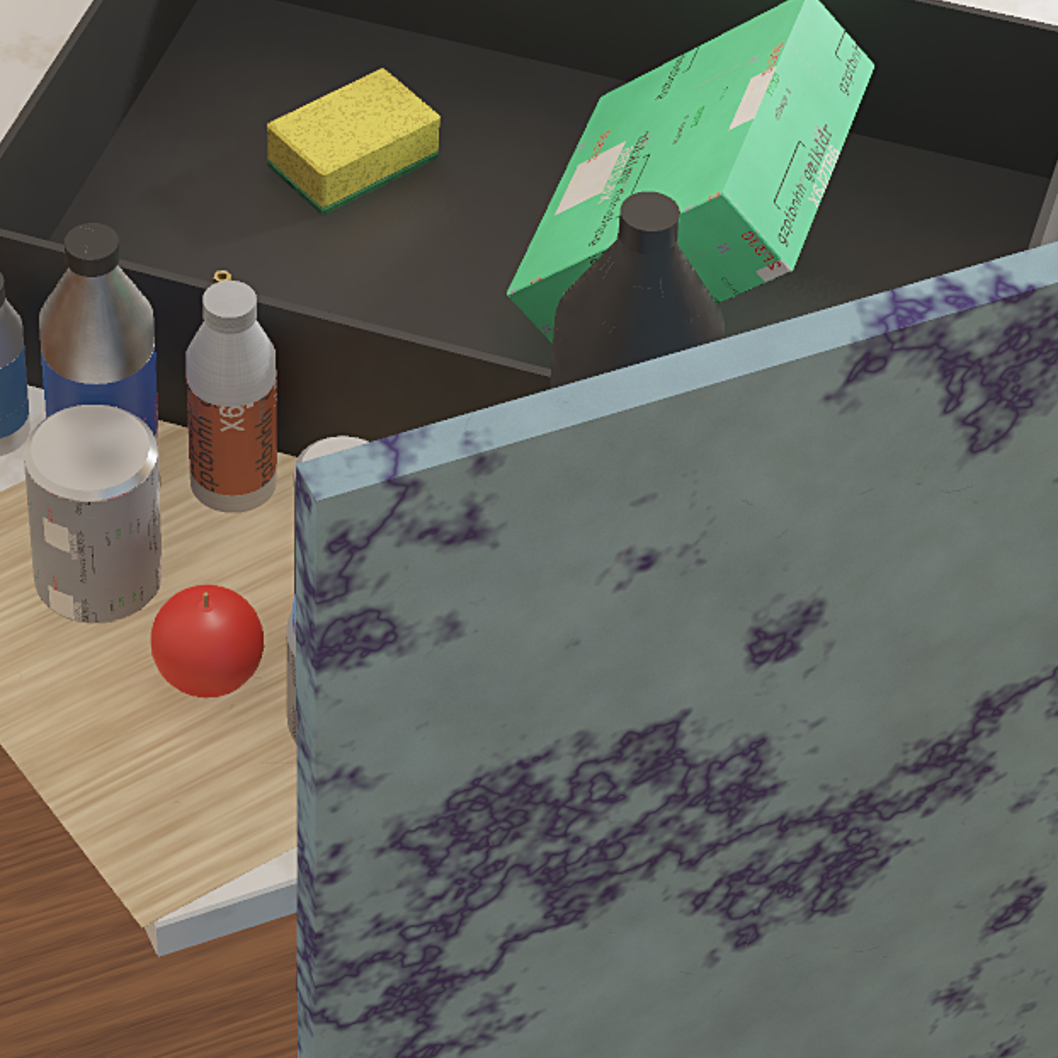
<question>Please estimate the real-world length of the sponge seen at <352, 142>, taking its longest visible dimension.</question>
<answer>Around 0.1 m.</answer>
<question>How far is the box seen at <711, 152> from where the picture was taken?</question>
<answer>Around 2.04 m.</answer>
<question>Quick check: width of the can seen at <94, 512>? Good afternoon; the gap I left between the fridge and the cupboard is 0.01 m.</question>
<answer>Around 0.07 m.</answer>
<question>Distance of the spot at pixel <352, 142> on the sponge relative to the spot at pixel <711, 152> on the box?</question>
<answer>Around 0.27 m.</answer>
